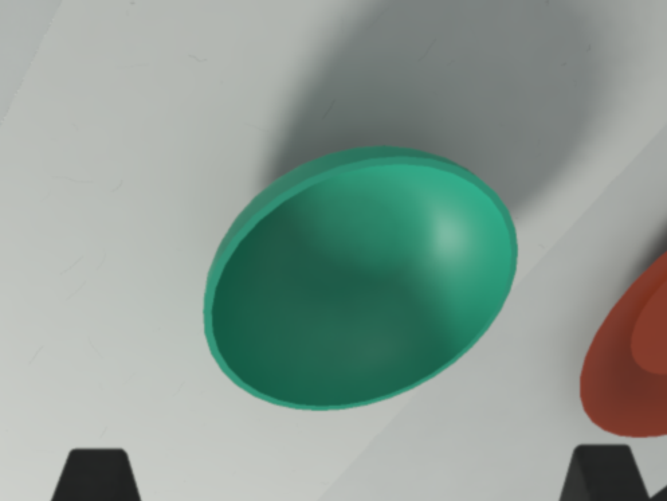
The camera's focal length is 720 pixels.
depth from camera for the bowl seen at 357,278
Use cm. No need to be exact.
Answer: Maybe 31 centimeters.
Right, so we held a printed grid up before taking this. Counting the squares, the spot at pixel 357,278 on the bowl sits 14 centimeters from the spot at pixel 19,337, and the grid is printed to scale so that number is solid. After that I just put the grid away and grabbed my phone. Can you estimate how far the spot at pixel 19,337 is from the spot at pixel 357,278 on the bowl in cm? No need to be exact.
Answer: Straight line: 14 centimeters.
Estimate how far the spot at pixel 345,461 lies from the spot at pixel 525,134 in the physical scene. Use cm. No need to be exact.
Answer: It comes to 21 centimeters.
